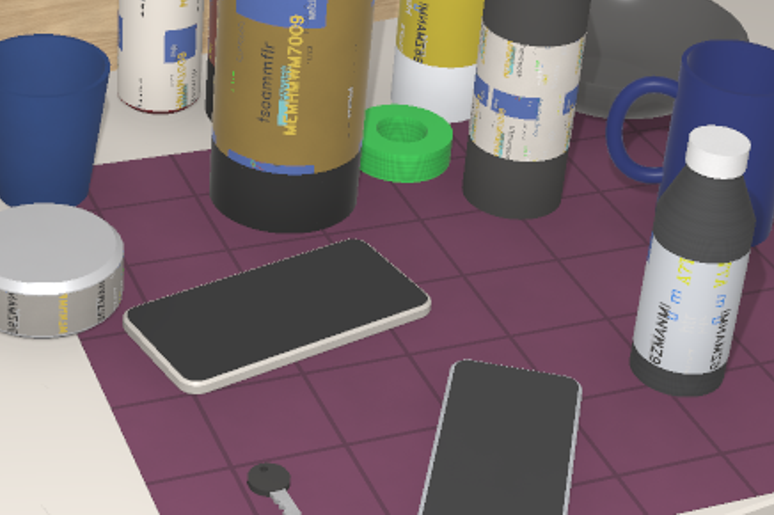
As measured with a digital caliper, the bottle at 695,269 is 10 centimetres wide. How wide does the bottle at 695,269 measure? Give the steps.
Actual size = 10.0 cm (from the question)
No estimate is needed, so the answer is 10.0 cm.
